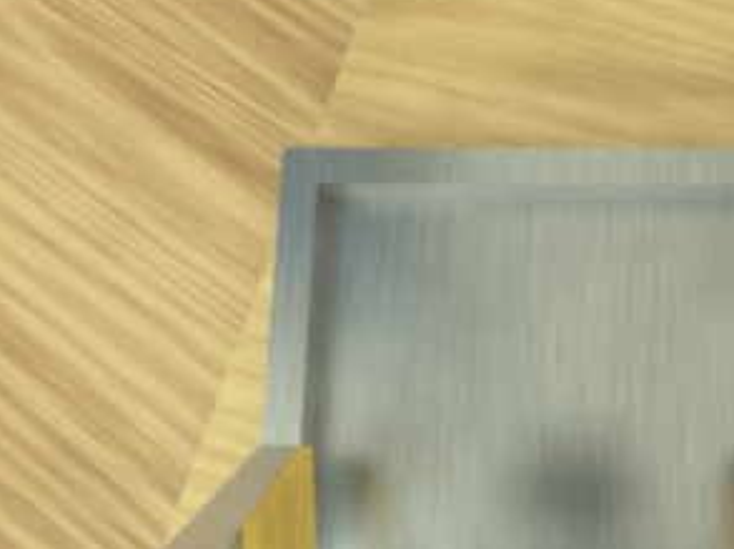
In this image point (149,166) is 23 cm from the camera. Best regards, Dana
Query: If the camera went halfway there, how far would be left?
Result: 11.5 cm
